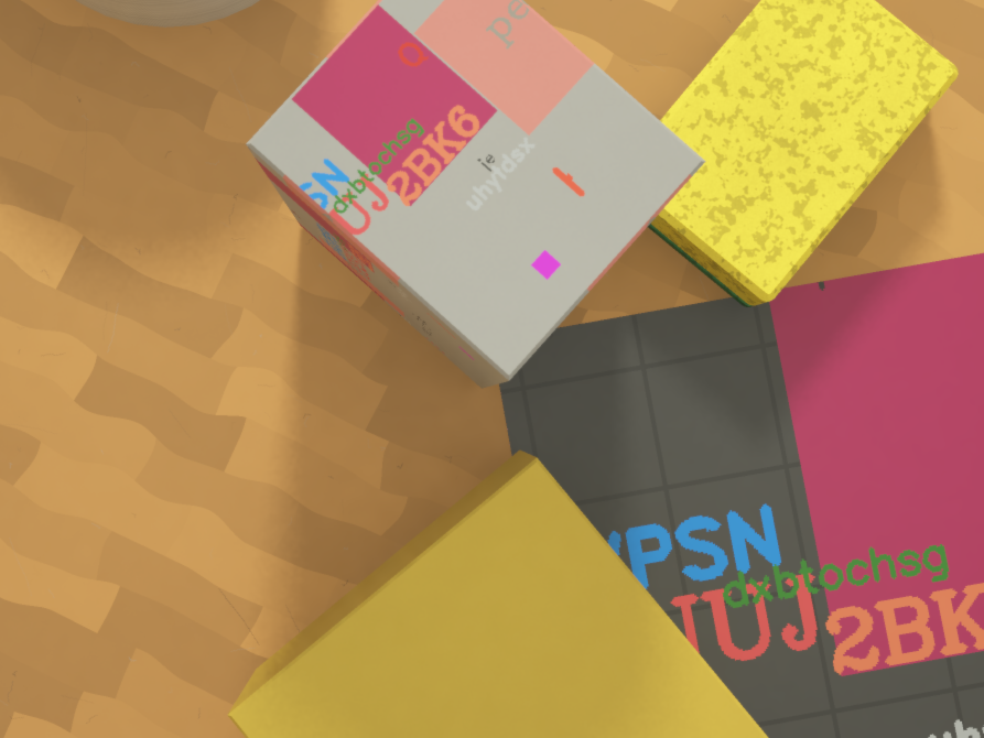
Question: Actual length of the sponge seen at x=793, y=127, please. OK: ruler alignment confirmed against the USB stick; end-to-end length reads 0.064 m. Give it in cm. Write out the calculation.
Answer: Distance ≈ 40.5 cm
Endpoints: (680, 254), (883, 8)
Apparent size = sqrt((883 - 680)^2 + (254 - 8)^2) = 319 px
Focal length ≈ 1390 px
Real size = distance * apparent size / focal length = 40.5 * 319 / 1390 = 9.3 cm
